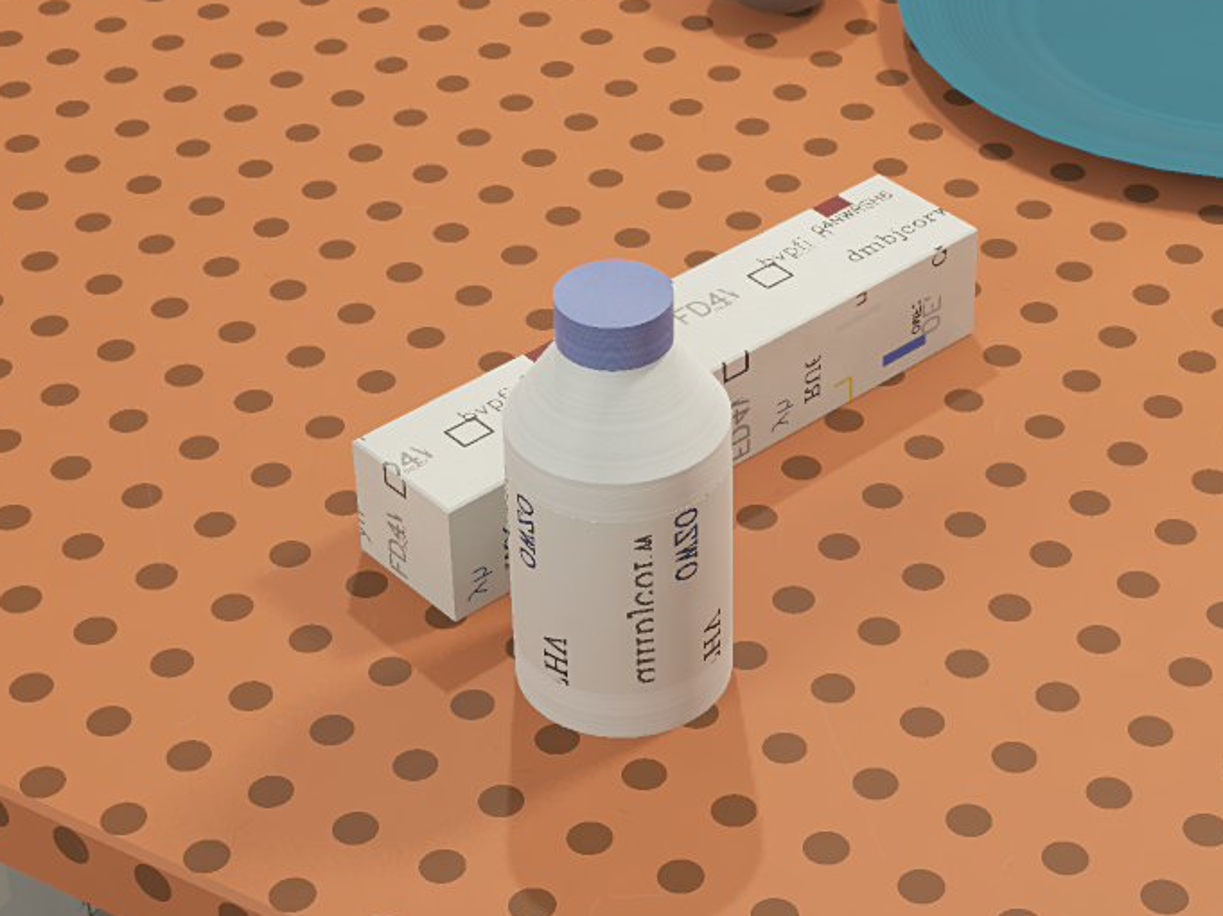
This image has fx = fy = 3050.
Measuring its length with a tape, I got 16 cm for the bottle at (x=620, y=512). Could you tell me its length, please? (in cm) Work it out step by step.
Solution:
Actual span ≈ 16.0 cm (given)
No estimate is needed, so the answer is 16.0 cm.
